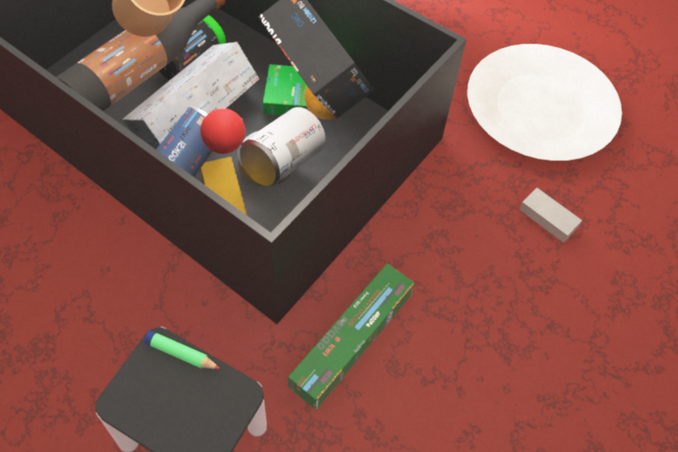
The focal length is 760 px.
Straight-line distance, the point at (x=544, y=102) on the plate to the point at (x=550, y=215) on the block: 228mm.
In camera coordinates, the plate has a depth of 1235mm.
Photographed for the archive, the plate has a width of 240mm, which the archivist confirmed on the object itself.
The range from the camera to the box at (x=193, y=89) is 1136mm.
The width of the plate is 240mm.
